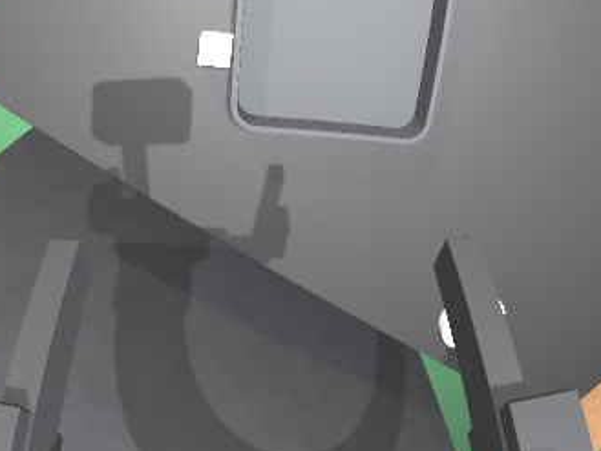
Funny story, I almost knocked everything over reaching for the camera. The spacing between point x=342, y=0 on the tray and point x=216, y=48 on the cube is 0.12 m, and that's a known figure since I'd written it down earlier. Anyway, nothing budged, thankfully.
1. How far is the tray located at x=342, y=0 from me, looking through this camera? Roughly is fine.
0.36 m
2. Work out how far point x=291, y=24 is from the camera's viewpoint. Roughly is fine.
0.37 m
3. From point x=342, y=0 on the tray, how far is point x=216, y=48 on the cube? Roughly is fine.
0.12 m
